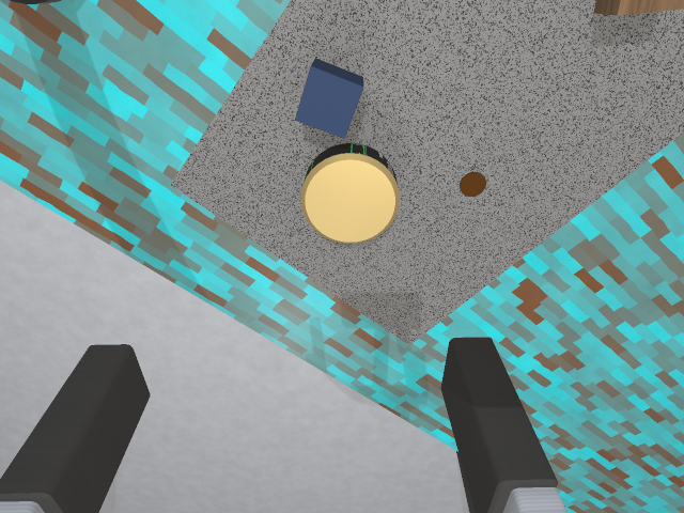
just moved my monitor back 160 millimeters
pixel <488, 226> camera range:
407 millimeters
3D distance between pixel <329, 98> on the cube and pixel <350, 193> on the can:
79 millimeters
